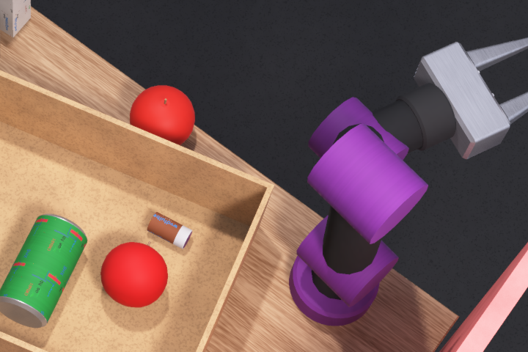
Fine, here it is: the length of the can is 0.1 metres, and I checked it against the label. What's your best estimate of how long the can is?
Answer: 0.1 metres
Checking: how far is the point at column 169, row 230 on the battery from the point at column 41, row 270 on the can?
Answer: 0.13 metres
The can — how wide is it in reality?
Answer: 0.05 metres
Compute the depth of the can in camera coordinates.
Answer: 1.23 metres
